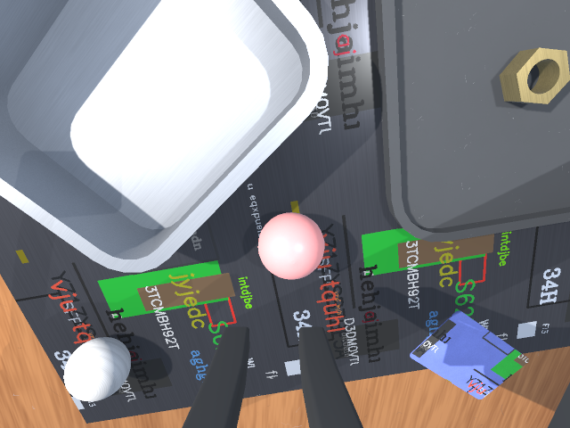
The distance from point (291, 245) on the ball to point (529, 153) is 15.6 cm.
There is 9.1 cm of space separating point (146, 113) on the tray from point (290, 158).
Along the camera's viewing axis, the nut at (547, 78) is 18.3 cm out.
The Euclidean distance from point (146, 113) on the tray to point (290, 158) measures 9.1 cm.
